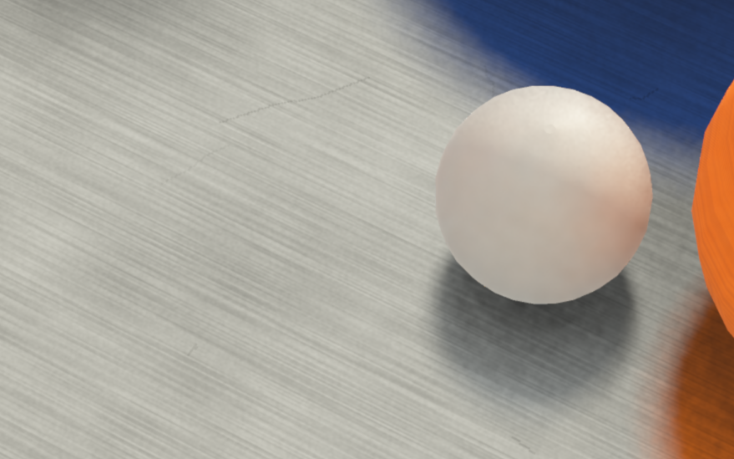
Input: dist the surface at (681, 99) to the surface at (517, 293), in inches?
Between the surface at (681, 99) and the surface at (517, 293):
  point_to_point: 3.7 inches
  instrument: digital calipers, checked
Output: 3.7 inches
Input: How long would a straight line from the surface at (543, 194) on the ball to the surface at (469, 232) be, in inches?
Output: about 0.9 inches
